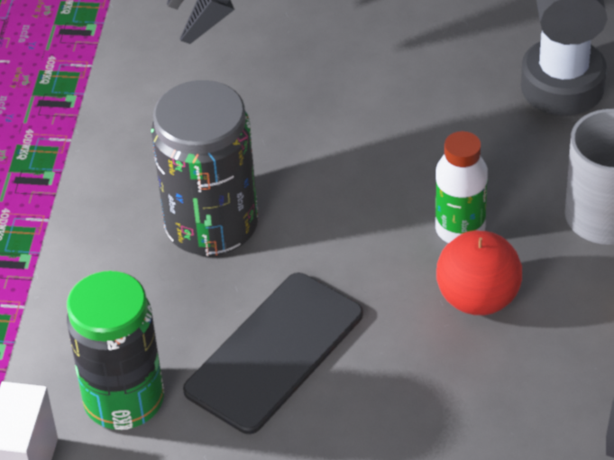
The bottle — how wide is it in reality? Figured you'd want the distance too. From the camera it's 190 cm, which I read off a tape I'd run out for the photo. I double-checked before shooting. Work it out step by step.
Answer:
Distance = 190.0 cm (given)
Opposite edges: (436, 186), (486, 187)
Size in the image = √((486 - 436)² + (187 - 186)²) = 50 px
Focal length ≈ 1950 px
Actual size = distance · size in the image / focal length = 190.0 · 50 / 1950 = 4.9 cm
